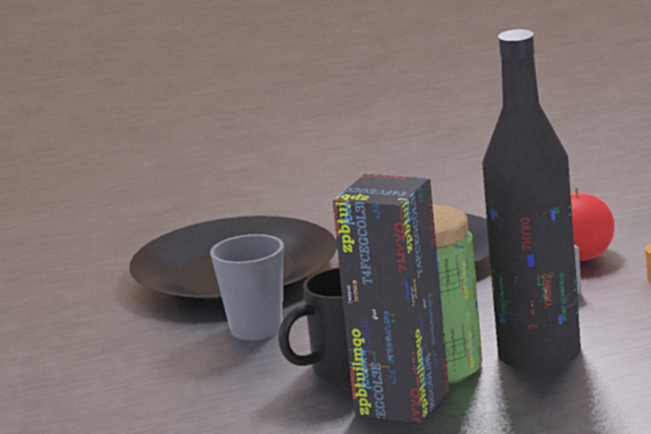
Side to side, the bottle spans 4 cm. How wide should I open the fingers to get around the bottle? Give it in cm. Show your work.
Actual span = 4.0 cm (given)
Answer: 4.0 cm
